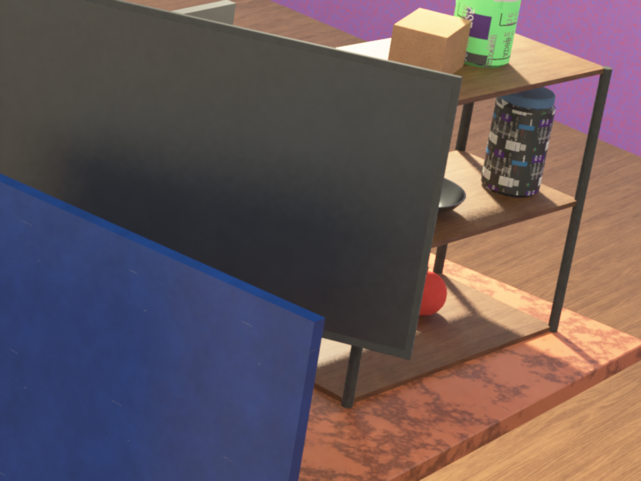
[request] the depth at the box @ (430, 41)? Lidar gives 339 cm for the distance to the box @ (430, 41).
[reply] 339 cm
